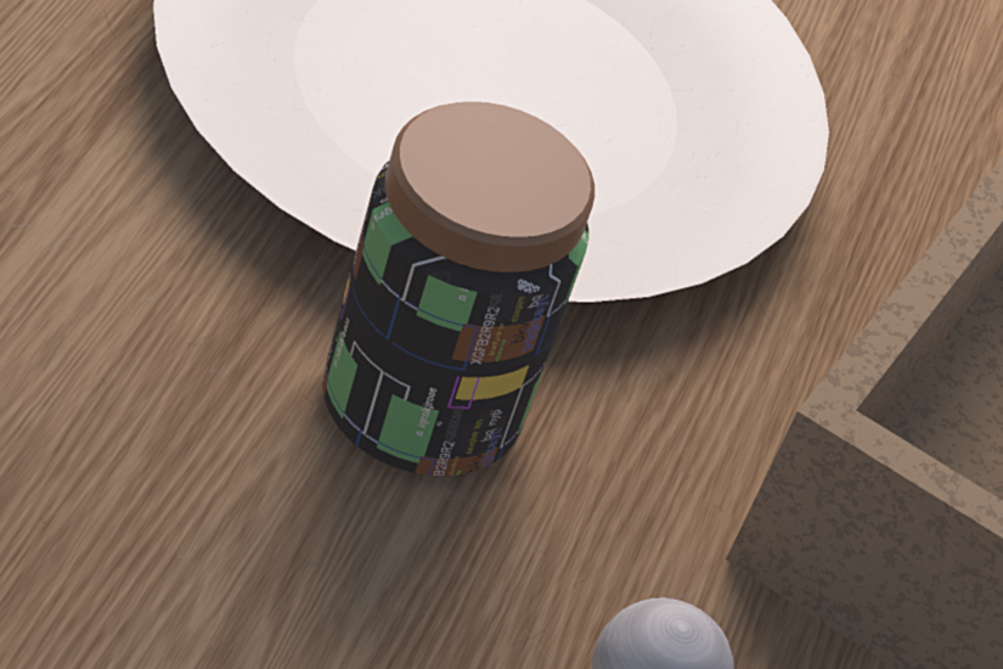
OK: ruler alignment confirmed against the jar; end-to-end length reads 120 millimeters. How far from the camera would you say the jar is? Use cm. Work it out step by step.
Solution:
Real size = 12.0 cm (given)
Endpoints: (396, 467), (516, 109)
Size in pixels = sqrt((516 - 396)^2 + (467 - 109)^2) = 378 px
Focal length: about 2350 px
Depth = focal length * real size / size in pixels = 2350 * 12.0 / 378 = 74.6 cm
